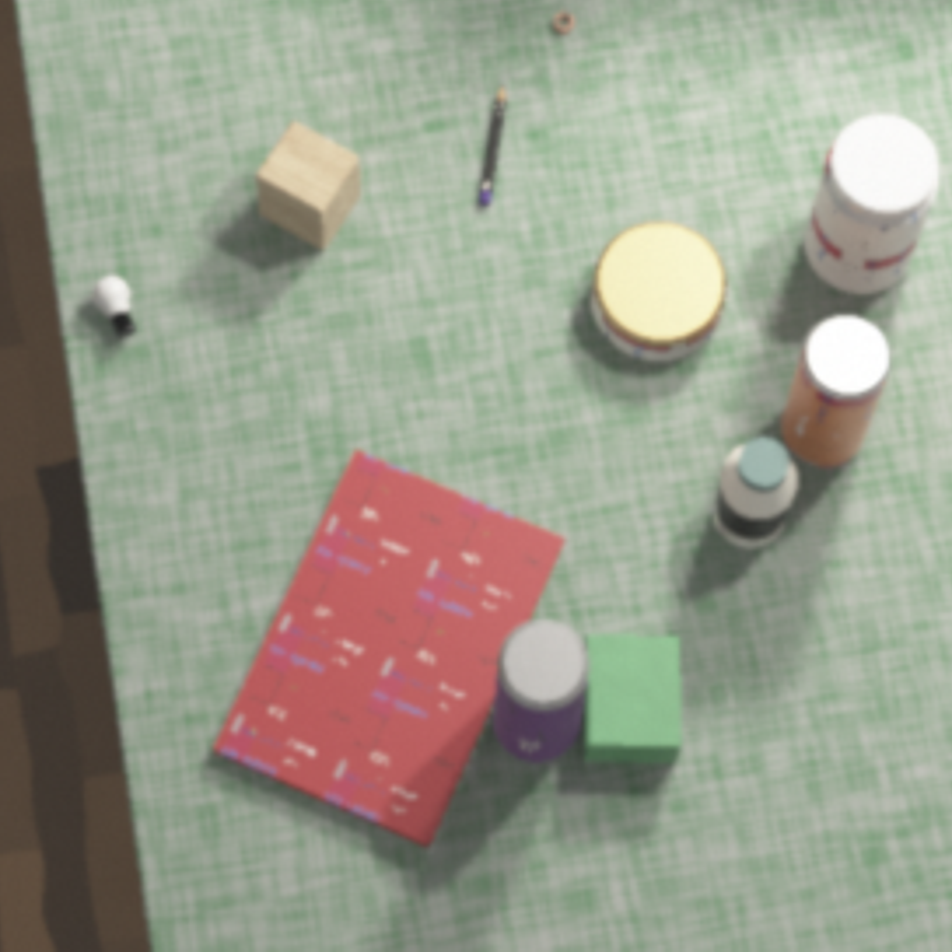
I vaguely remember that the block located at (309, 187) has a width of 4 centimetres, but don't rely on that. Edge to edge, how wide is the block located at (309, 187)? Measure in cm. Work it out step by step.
Depth ~ 210.3 cm
Endpoints: (268, 163), (350, 209)
Span in pixels = sqrt((350 - 268)**2 + (209 - 163)**2) = 94 px
Focal length ~ 3310 px
True span = depth * span in pixels / focal length = 210.3 * 94 / 3310 = 6.0 cm
